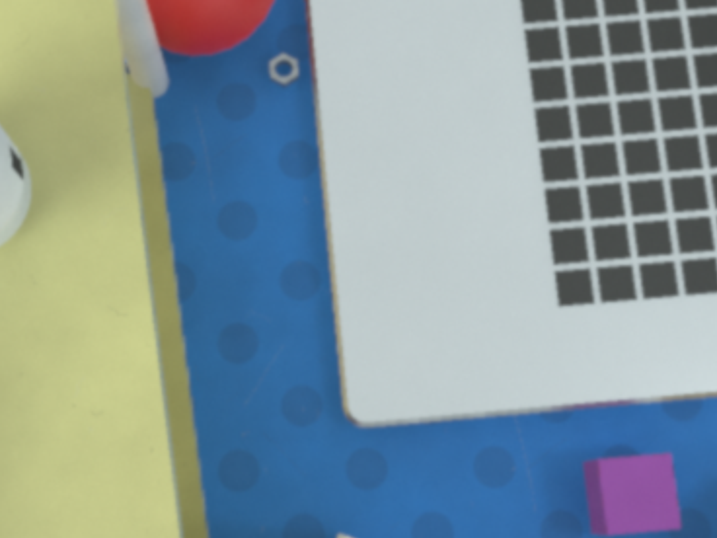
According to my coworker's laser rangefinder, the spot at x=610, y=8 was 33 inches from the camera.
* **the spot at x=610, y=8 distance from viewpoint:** 33 inches
